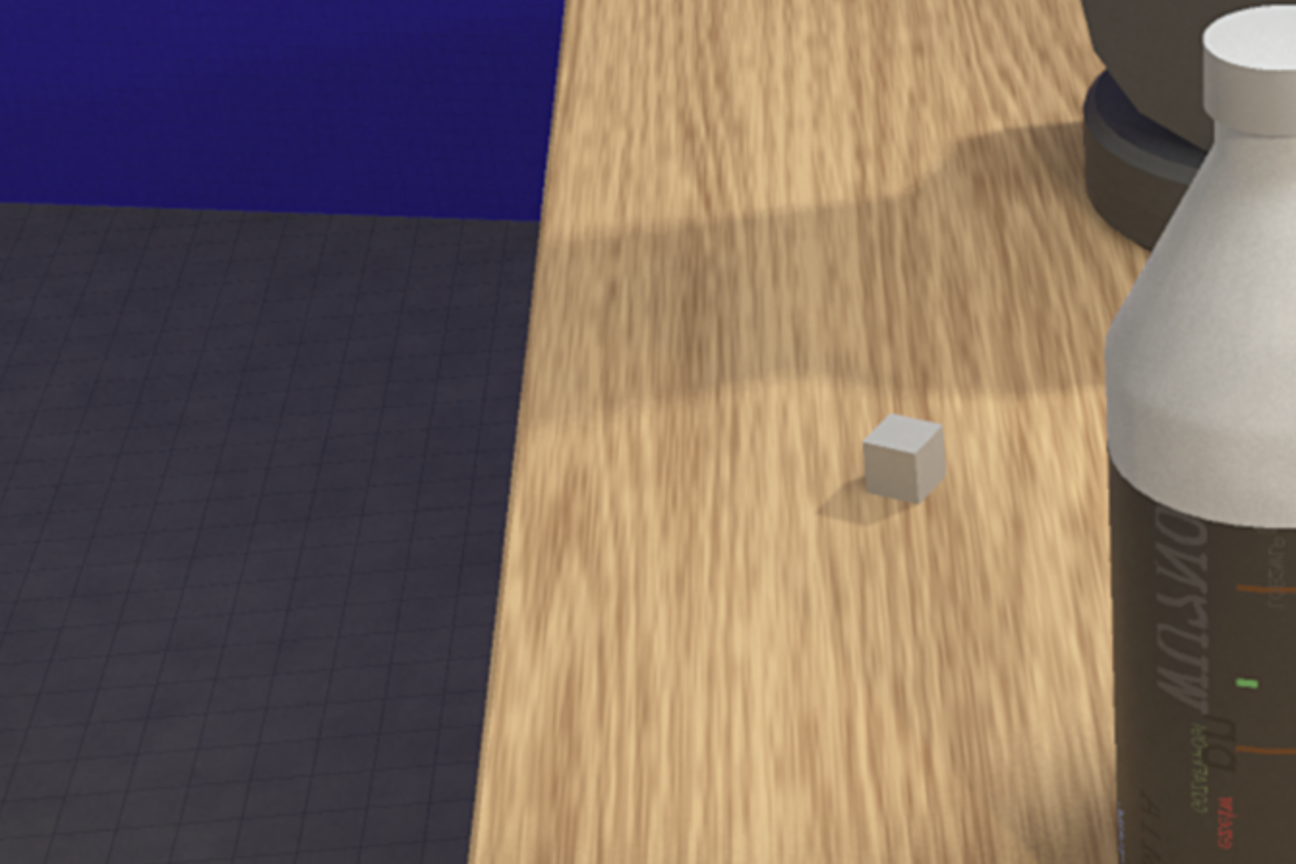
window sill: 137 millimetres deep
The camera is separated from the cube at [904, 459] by 794 millimetres.
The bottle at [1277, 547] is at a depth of 550 millimetres.
